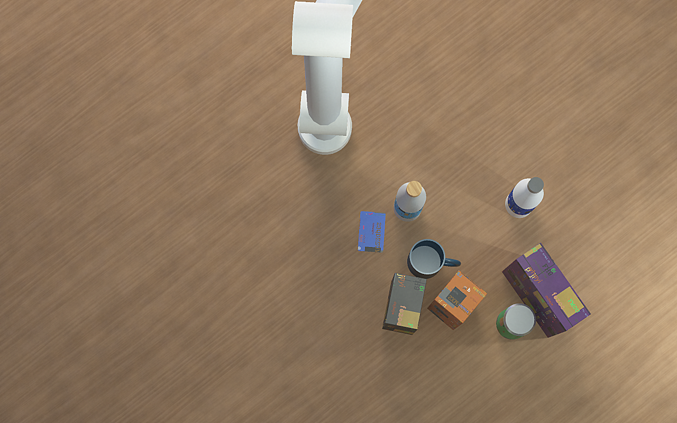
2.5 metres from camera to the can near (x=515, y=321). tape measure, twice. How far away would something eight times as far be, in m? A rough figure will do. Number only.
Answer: 20
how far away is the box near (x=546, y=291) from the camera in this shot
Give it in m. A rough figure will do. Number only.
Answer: 2.4
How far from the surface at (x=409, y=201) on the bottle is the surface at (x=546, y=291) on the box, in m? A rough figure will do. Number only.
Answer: 0.3
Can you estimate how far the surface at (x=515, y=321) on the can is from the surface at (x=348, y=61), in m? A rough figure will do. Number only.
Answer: 0.7
